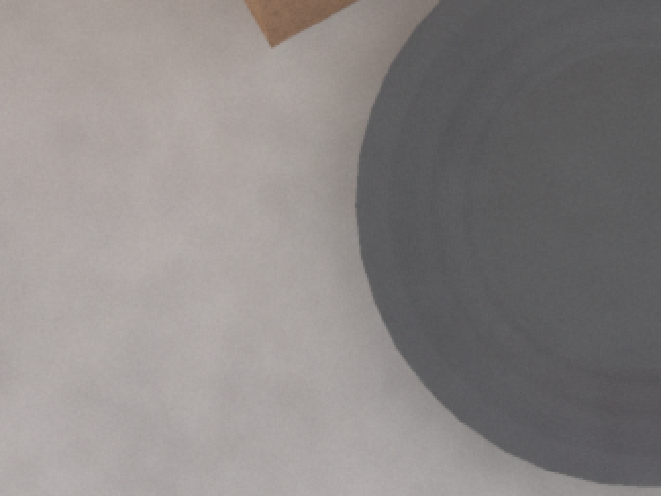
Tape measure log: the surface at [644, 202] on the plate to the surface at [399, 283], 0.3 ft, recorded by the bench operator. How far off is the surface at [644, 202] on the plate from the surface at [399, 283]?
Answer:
0.3 ft
